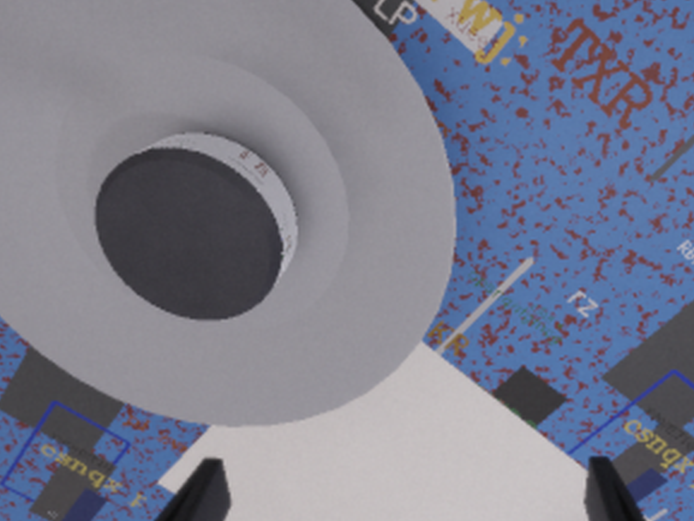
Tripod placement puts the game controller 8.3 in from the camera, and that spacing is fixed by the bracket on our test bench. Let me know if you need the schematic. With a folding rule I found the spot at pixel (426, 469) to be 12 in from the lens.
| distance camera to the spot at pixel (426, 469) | 12 in |
